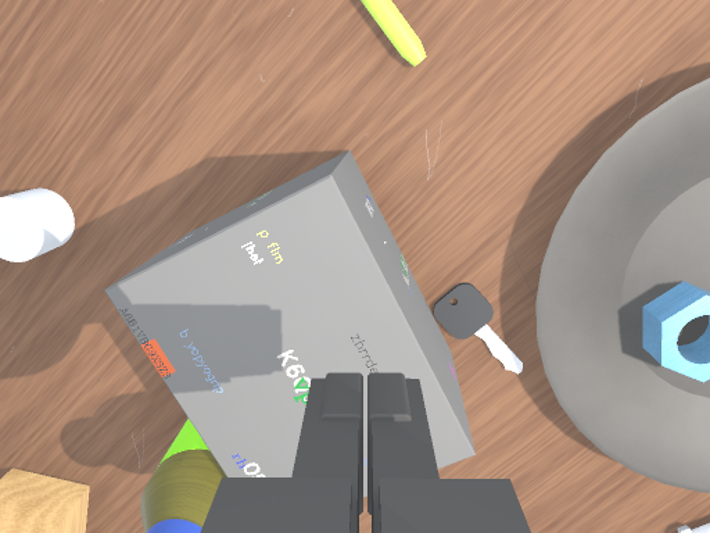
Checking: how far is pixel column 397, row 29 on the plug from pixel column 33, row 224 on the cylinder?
188 mm.
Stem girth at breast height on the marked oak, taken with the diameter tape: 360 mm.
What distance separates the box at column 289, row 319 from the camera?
196 mm.
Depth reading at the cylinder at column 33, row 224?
258 mm.
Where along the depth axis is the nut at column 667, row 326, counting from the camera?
256 mm.
